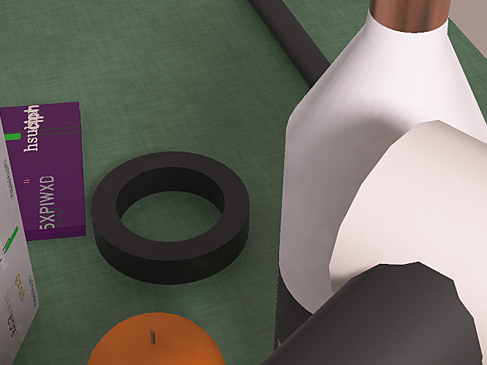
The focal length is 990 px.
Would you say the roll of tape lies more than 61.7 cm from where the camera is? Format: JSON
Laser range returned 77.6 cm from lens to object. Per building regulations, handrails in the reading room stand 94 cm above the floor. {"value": true}
